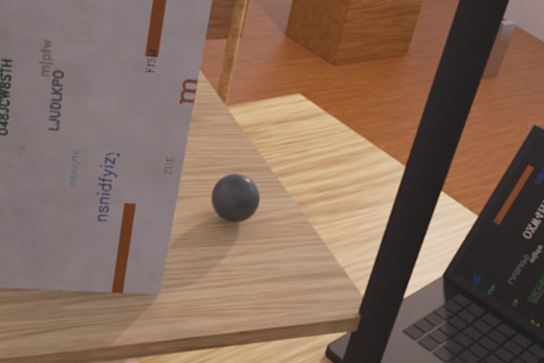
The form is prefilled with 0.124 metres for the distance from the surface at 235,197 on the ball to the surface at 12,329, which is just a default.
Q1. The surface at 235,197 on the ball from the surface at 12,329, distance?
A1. 0.134 metres

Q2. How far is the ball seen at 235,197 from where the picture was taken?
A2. 0.432 metres

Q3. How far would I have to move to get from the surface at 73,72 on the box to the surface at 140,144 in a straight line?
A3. 0.042 metres

